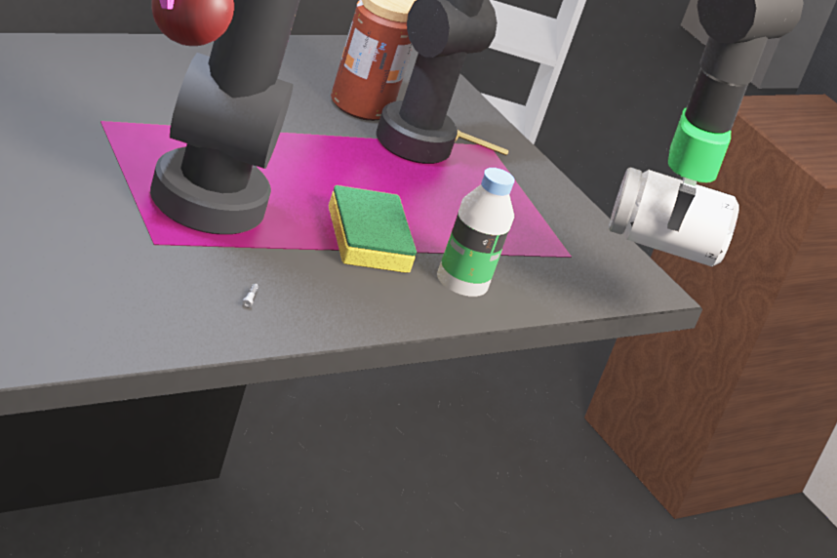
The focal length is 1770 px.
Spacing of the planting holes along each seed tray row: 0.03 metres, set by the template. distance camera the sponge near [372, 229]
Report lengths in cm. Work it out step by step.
Physical size ≈ 7.9 cm
Edges: (333, 223), (411, 234)
Size in pixels = √((411 - 333)² + (234 - 223)²) = 79 px
Distance = focal length · physical size / size in pixels = 1770 · 7.9 / 79 = 177.0 cm
